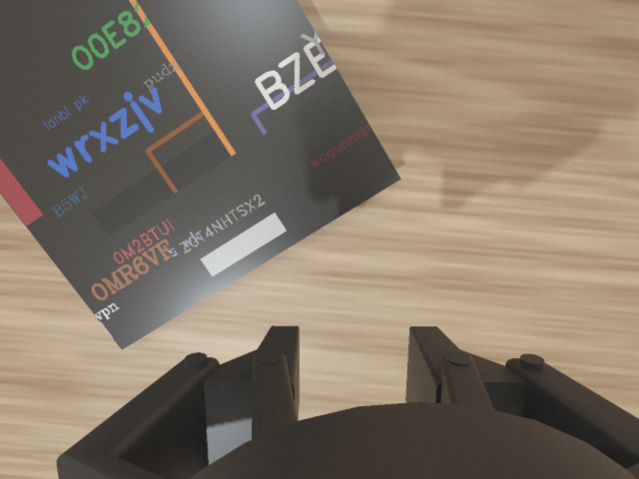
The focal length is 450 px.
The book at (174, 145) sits 17 centimetres from the camera.
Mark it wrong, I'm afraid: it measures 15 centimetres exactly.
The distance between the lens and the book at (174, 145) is 15 centimetres.
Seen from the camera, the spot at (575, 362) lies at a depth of 17 centimetres.
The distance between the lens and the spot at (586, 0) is 15 centimetres.
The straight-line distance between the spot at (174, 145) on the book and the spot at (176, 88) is 2 centimetres.
